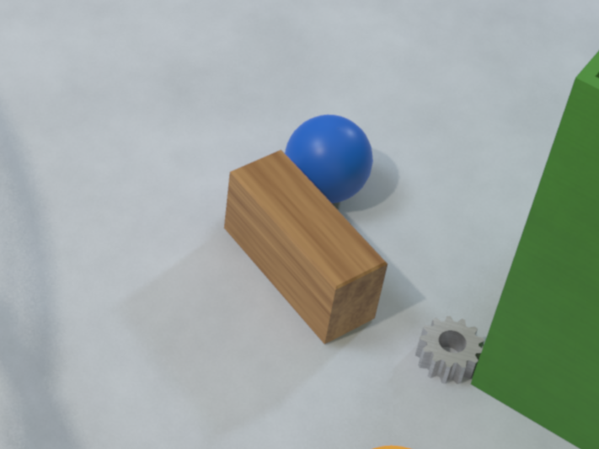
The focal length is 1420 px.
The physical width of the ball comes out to 38 millimetres.
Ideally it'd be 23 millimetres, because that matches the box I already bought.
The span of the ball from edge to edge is 38 millimetres.
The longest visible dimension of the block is 85 millimetres.
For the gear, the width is 25 millimetres.
